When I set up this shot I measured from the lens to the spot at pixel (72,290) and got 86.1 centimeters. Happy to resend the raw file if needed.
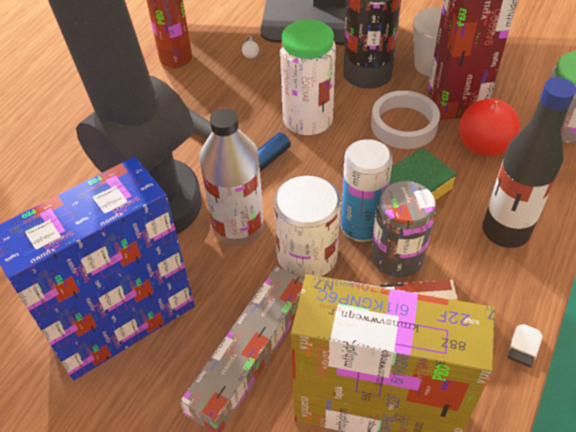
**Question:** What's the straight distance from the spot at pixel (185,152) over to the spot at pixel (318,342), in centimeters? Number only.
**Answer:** 63.8

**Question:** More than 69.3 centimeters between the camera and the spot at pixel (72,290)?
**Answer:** Yes

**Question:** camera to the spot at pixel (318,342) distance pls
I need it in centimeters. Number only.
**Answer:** 75

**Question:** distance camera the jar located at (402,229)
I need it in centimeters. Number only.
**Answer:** 99.7

